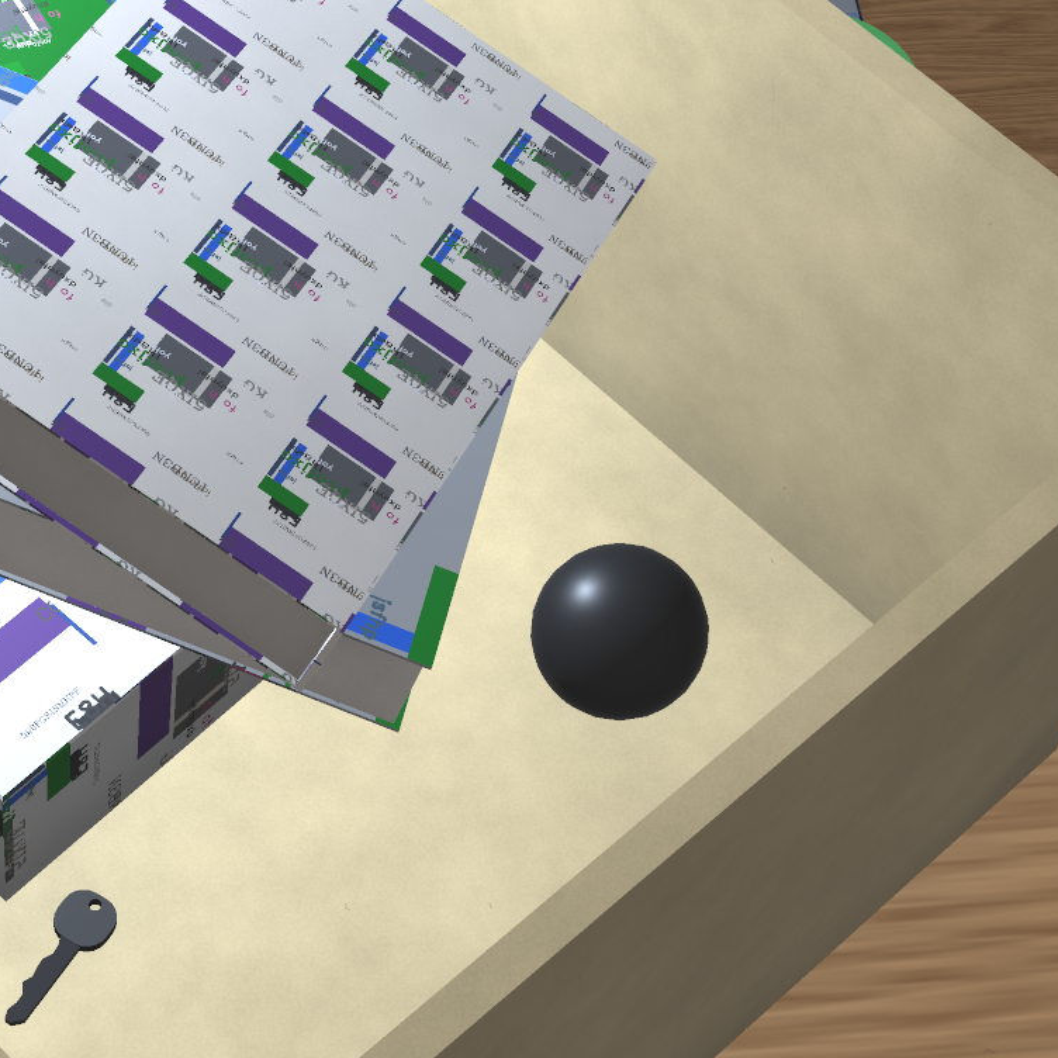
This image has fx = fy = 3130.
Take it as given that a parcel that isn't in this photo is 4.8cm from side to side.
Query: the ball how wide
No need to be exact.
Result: 6cm.
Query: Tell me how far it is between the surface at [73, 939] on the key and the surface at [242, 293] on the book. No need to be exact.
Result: 23cm.
